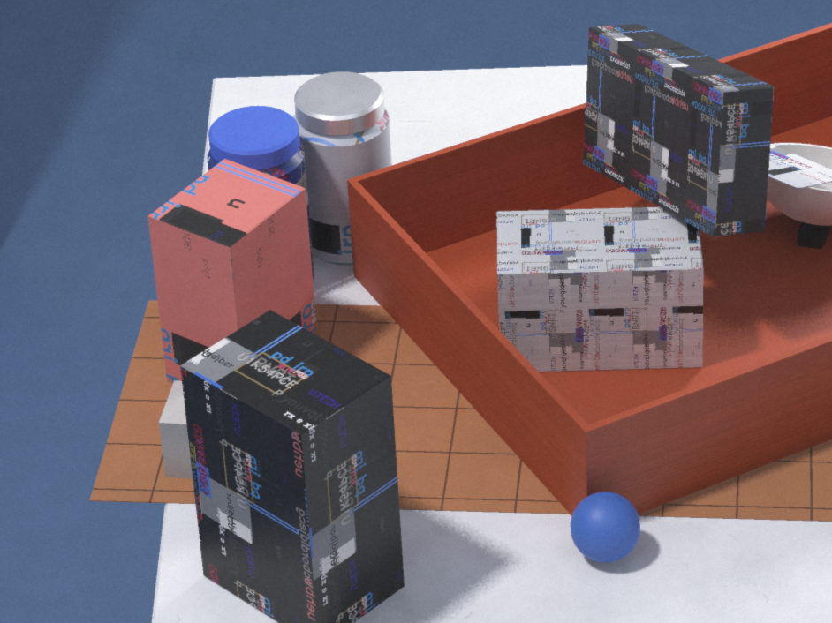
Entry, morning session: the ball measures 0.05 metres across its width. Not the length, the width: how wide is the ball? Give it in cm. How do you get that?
Actual size = 5.0 cm (given)
So the width is 5.0 cm.
